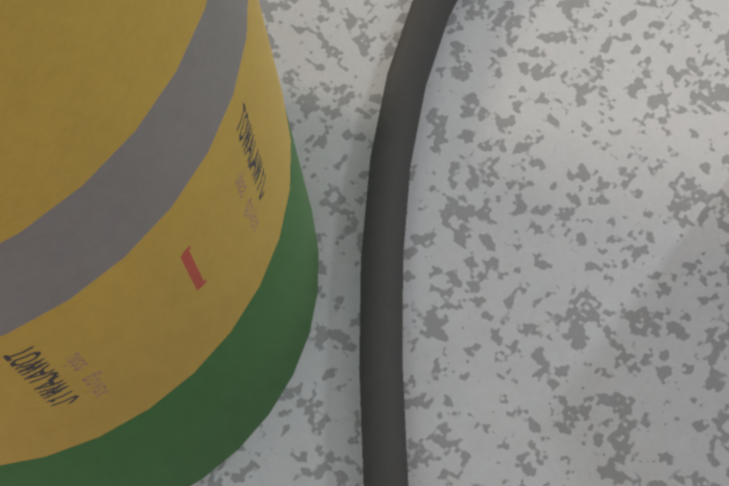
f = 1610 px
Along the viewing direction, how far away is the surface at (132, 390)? I'd say 0.186 metres.
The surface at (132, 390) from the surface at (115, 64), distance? They're about 0.063 metres apart.
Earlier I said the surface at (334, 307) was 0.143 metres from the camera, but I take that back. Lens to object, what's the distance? The camera is 0.24 metres from the surface at (334, 307).
